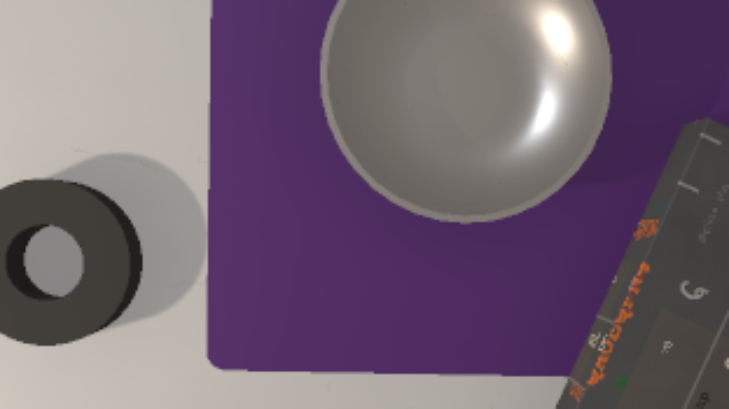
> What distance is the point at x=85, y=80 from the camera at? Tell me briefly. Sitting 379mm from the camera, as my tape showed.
379mm, as you mentioned.
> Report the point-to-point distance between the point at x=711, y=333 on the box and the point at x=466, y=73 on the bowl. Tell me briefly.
159mm
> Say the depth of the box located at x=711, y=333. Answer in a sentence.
The depth is 346mm.
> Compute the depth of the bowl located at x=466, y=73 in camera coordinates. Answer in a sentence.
The camera is 373mm from the bowl located at x=466, y=73.
